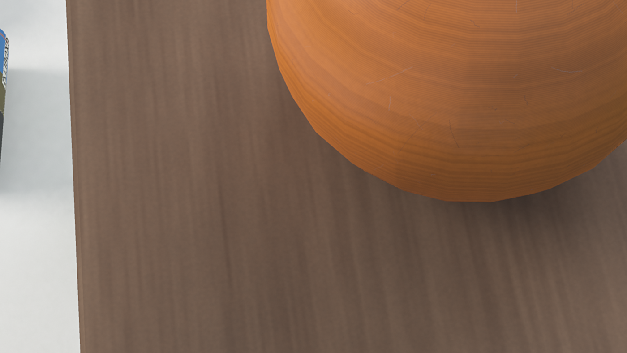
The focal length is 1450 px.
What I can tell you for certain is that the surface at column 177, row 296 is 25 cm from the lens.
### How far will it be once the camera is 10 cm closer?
15 cm

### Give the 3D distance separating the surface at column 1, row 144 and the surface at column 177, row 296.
30.9 cm

